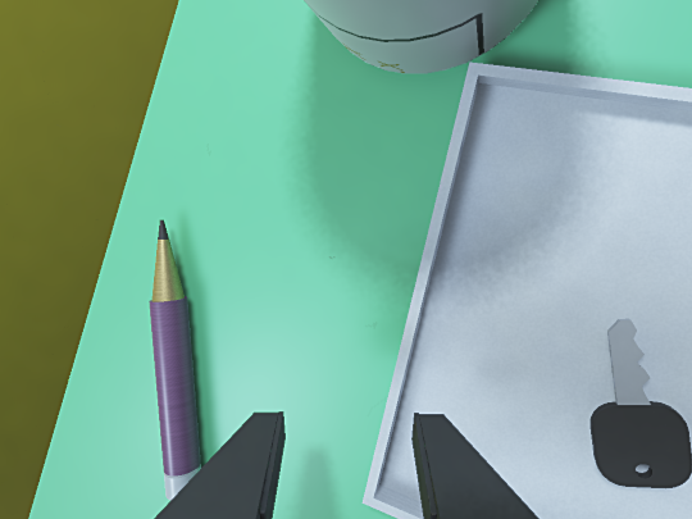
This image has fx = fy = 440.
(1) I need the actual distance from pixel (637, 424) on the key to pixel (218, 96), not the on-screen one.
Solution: about 17 centimeters
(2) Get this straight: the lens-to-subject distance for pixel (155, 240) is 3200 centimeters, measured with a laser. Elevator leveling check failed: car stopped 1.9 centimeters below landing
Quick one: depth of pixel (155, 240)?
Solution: 3200 centimeters can't be right. It looks like about 18 centimeters.
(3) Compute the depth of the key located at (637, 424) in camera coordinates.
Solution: about 12 centimeters
